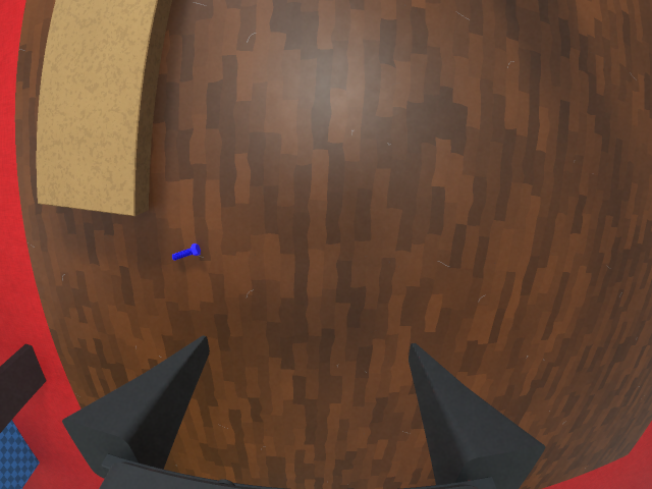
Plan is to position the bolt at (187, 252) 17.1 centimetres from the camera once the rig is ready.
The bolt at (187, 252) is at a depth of 23.2 centimetres.
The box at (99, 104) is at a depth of 18.2 centimetres.
